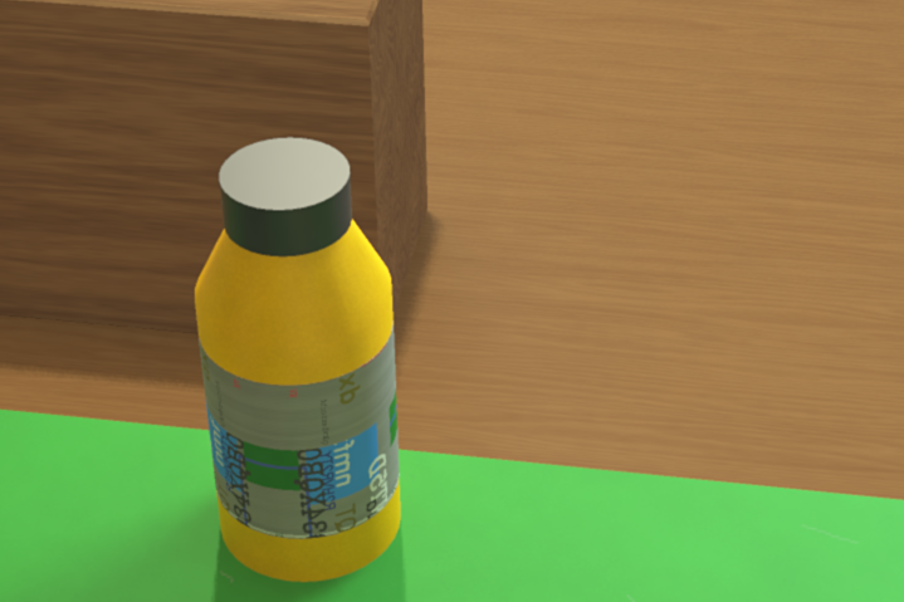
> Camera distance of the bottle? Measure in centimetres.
45.8
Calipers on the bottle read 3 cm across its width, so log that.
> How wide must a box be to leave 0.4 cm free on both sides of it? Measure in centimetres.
3.8
